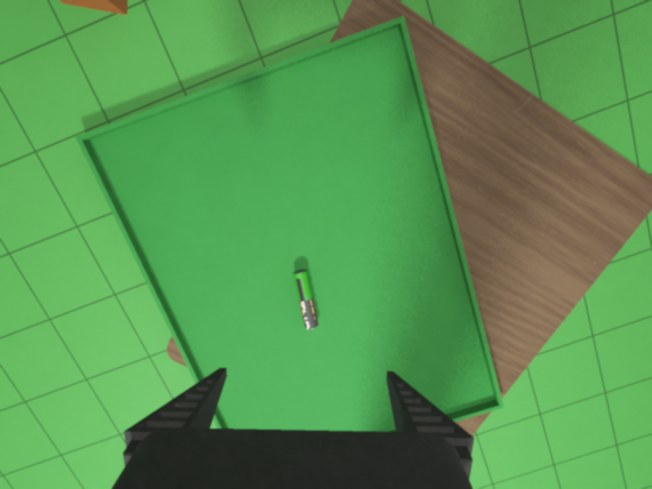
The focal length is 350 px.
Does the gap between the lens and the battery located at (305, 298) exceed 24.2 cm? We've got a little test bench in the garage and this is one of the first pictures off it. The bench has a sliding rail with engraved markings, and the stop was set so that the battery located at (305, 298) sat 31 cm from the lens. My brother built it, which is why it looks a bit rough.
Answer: yes
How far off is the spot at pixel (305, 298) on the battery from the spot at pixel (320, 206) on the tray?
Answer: 8.1 cm
